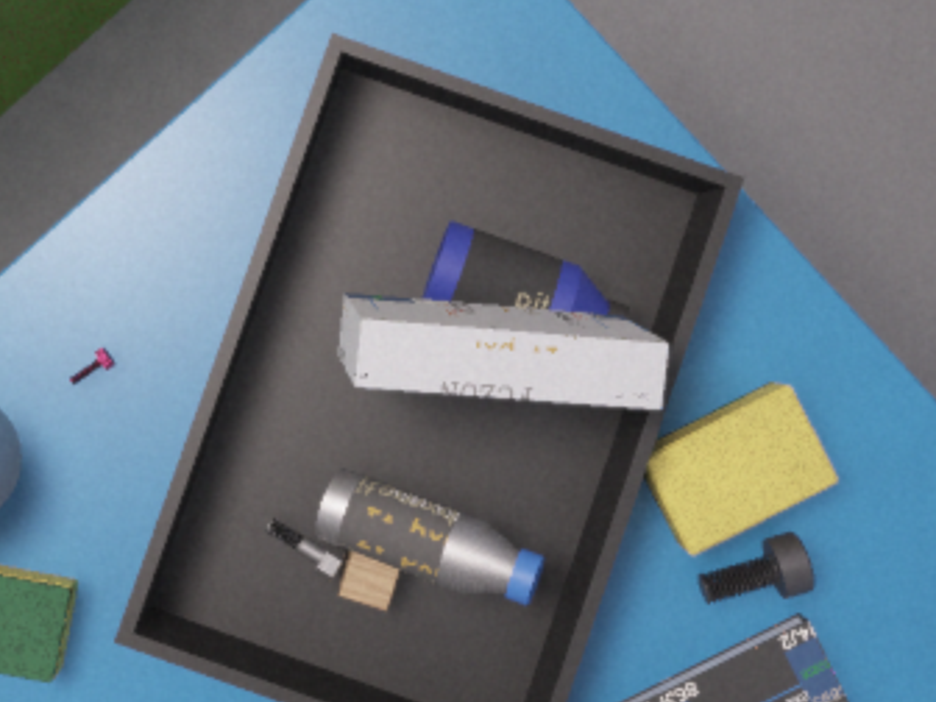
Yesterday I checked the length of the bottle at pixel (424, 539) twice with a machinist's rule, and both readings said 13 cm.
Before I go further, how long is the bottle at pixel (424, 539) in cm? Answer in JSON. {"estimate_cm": 13}
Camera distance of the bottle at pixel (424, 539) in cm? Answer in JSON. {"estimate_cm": 82.6}
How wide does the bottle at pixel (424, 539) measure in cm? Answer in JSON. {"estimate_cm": 4.1}
